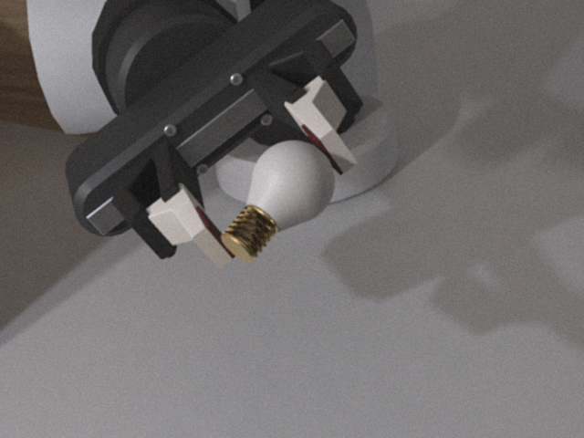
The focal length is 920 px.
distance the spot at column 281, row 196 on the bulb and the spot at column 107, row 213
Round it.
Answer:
About 11 centimetres, straight-line.
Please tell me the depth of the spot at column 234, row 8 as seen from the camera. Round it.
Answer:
It's about 47 centimetres away.
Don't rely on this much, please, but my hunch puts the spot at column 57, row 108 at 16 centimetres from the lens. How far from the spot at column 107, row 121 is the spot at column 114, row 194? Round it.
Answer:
Roughly 16 centimetres in a straight line.
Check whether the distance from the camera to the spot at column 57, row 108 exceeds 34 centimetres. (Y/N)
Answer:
Y
